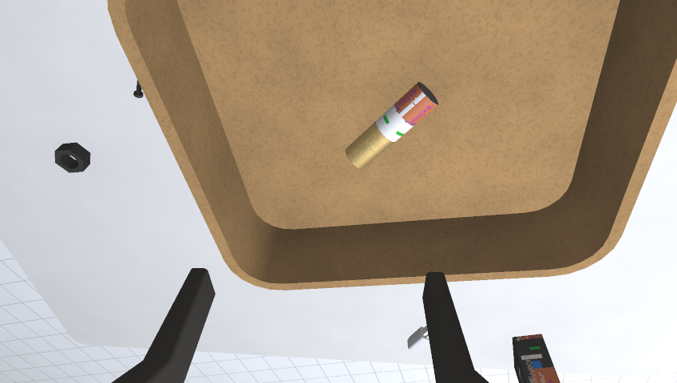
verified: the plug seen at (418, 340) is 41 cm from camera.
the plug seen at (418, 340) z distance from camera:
41 cm
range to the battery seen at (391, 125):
25 cm
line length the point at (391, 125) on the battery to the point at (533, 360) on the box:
30 cm
